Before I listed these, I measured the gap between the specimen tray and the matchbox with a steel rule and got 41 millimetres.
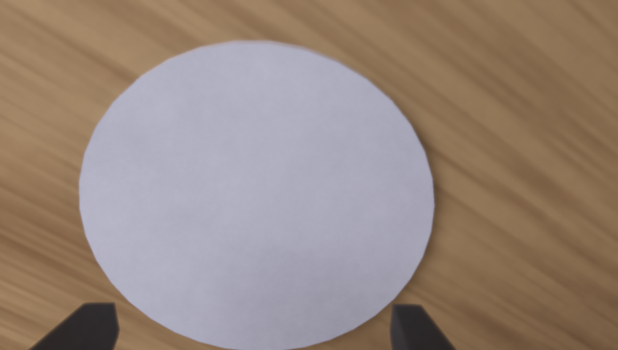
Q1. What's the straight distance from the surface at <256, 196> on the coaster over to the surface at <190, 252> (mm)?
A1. approx 27 millimetres

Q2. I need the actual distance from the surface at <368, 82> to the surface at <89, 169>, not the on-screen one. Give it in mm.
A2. Just about 76 millimetres.

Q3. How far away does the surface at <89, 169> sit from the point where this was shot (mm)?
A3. 134 millimetres or so.

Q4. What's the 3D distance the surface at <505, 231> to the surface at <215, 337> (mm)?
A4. Around 95 millimetres, point to point.

